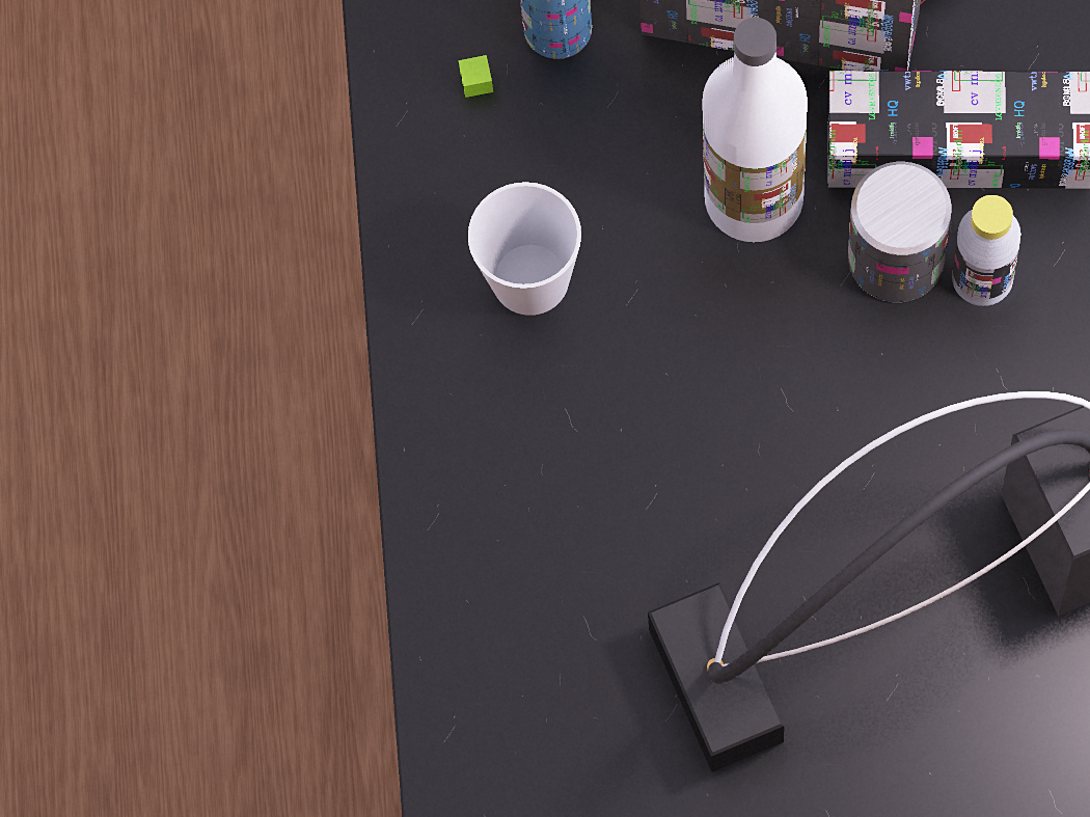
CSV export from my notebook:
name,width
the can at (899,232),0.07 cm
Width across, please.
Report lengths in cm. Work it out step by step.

0.07 cm can't be right, so I'll go by the picture.
Depth ≈ 312.6 cm
Opposite edges: (851, 226), (947, 237)
Size in pixels = √((947 − 851)² + (237 − 226)²) = 97 px
Focal length ≈ 4250 px
True size = depth × size in pixels ÷ focal length = 312.6 × 97 ÷ 4250 = 7.1 cm
